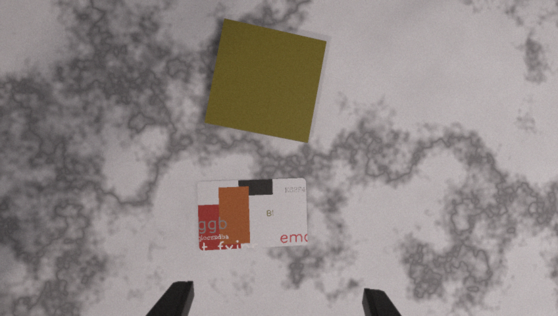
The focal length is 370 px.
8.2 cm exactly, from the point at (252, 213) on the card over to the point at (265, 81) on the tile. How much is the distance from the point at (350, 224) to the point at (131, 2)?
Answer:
Straight line: 19.2 cm.
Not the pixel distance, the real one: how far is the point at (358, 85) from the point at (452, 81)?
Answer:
I get 6.4 cm.
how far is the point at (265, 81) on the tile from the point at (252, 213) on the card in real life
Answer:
It comes to 8.2 cm.
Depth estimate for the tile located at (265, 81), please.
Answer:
The camera is 22.5 cm from the tile located at (265, 81).
